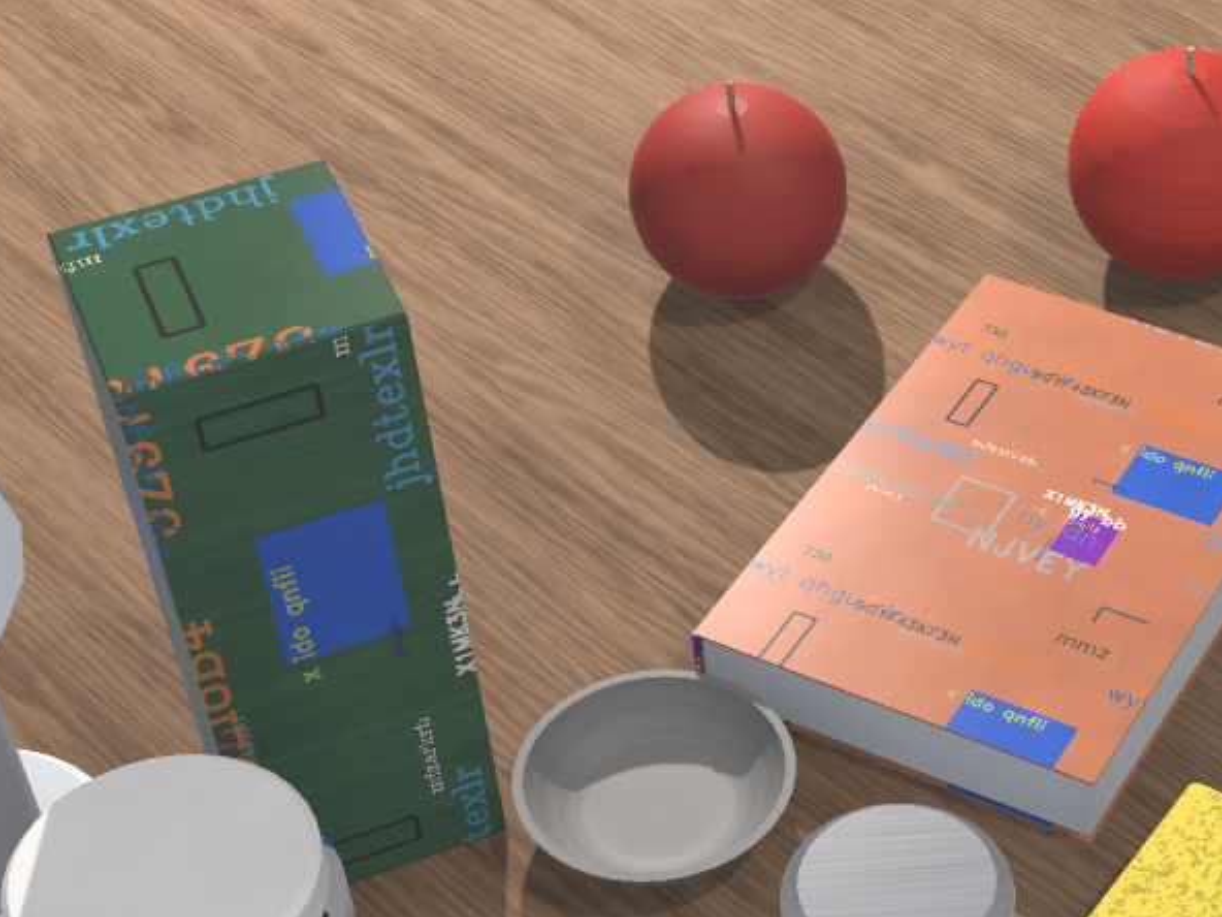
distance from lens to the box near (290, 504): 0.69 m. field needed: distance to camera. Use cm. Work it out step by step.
Distance from the camera = 69.0 cm (from the question)
Answer: 69.0 cm
